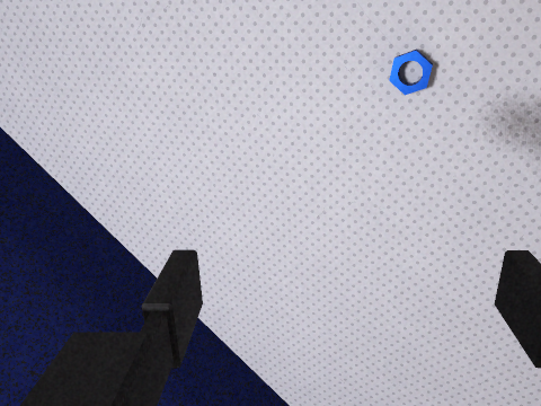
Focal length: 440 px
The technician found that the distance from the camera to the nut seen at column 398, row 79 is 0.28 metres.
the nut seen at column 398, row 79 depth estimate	0.28 metres
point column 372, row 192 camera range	0.33 metres
